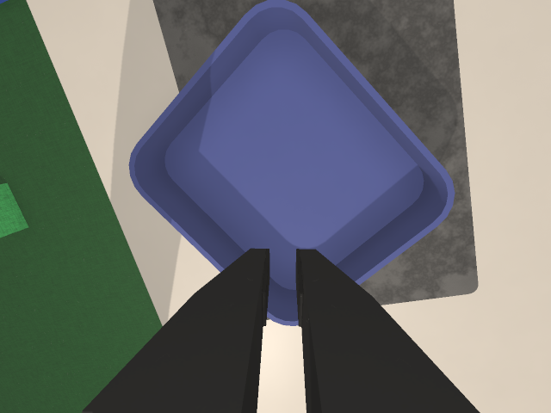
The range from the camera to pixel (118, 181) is 371 millimeters.
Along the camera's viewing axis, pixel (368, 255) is 317 millimeters out.
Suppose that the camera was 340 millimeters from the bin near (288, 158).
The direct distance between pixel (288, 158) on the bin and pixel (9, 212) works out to 1571 millimeters.
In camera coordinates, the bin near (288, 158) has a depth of 340 millimeters.
